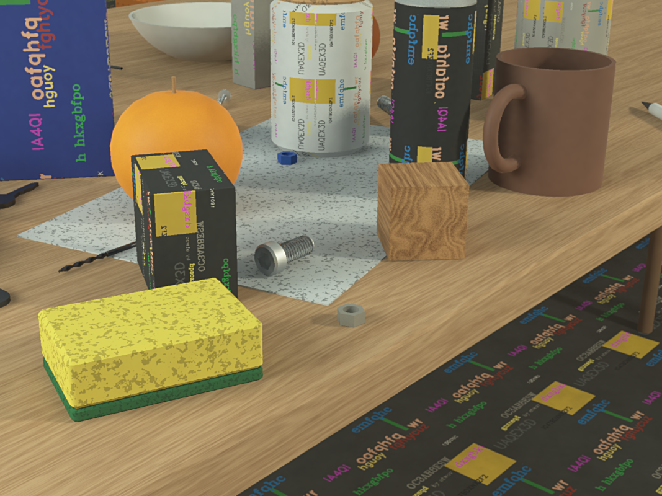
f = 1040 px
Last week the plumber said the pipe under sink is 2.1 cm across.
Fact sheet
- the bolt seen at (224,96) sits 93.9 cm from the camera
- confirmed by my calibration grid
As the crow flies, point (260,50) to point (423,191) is 44.1 cm.
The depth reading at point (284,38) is 76.2 cm.
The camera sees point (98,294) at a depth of 55.8 cm.
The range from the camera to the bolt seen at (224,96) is 93.9 cm.
